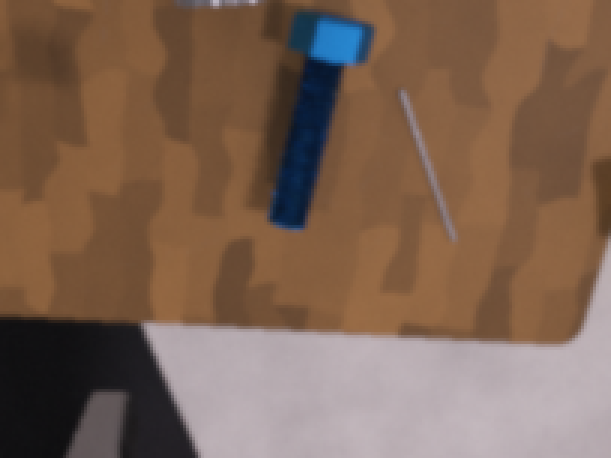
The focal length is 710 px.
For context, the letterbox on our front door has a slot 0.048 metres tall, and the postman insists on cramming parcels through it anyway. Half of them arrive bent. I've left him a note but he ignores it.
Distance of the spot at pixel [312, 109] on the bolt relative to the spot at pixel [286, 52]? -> ~0.033 metres.
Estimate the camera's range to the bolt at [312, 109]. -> ~0.311 metres.
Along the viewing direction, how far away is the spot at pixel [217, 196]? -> ~0.343 metres.
